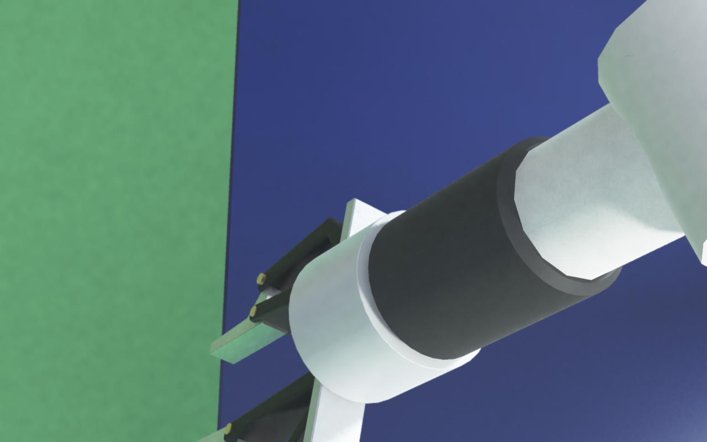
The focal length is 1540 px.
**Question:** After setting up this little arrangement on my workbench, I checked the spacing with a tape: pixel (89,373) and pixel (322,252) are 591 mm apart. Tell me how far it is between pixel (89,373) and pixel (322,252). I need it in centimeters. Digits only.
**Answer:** 59.1

